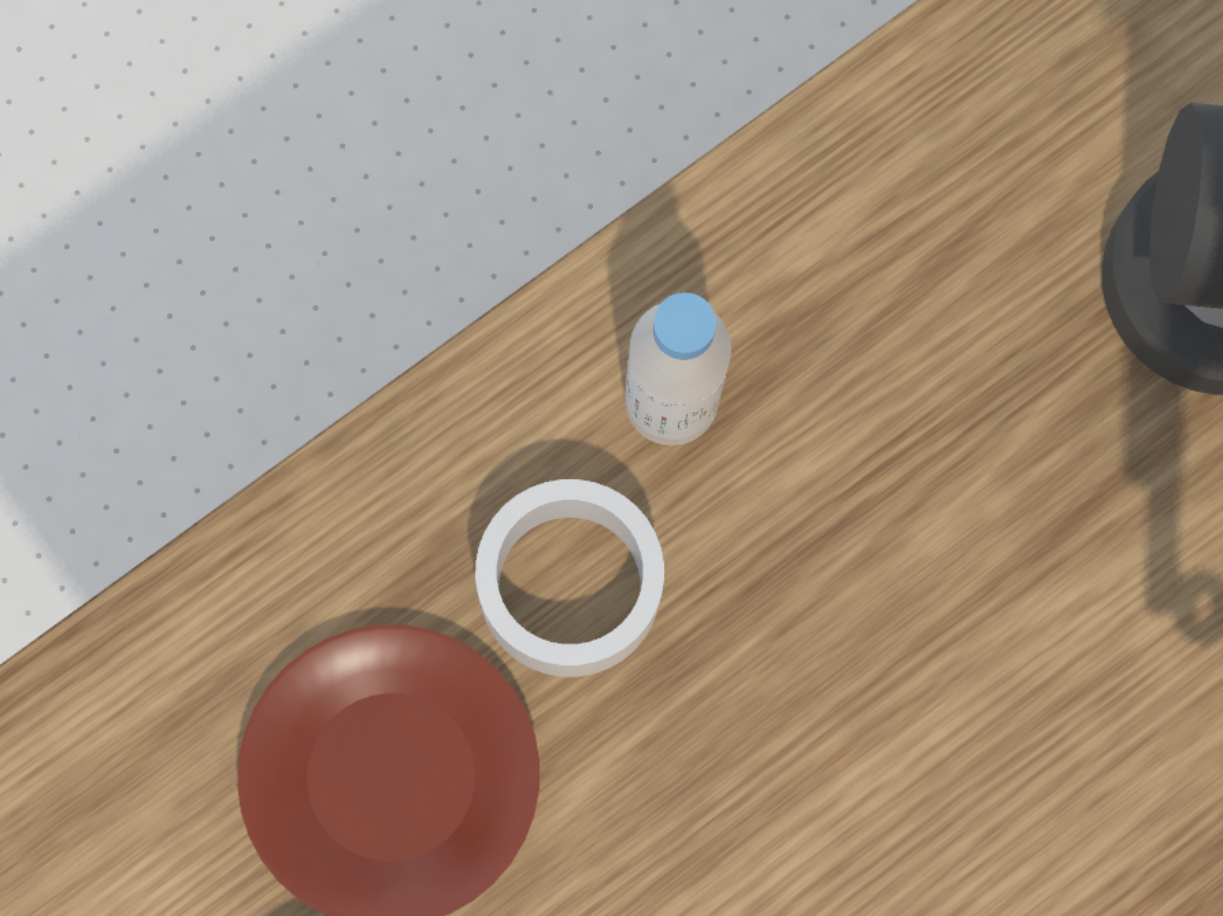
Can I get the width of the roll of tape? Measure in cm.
9.7 centimeters
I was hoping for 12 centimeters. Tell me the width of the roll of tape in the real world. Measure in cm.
9.7 centimeters
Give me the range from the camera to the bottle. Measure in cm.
111.8 centimeters
